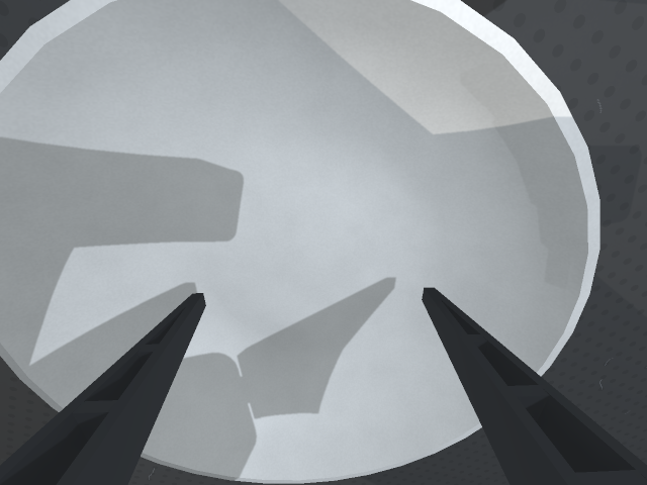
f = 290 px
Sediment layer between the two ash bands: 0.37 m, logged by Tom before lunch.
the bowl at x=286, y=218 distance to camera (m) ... 0.111
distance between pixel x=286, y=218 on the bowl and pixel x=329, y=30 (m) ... 0.062
